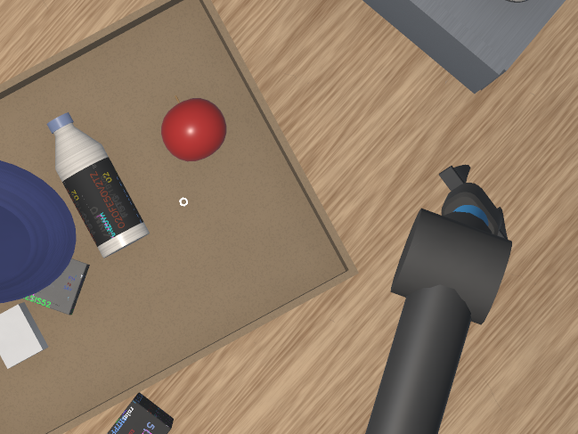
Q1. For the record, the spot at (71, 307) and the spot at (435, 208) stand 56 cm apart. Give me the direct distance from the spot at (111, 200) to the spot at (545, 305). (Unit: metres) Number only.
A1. 0.66

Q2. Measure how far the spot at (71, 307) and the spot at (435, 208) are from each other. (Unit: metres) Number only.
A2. 0.56

